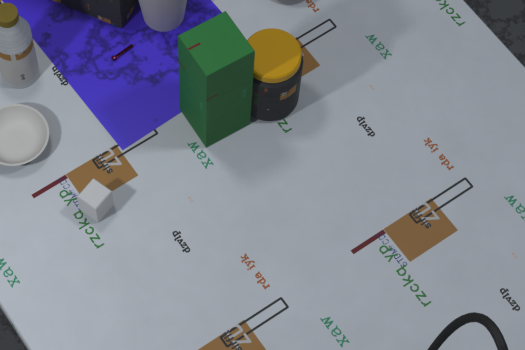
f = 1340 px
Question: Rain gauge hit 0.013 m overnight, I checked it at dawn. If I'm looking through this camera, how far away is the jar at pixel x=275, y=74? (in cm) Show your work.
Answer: Real size ≈ 6.5 cm
Edge pixels: (253, 75), (301, 73)
Apparent size = sqrt((301 - 253)^2 + (75 - 73)^2) = 48 px
Distance from the camera = focal length * real size / apparent size = 1340 * 6.5 / 48 = 181.5 cm
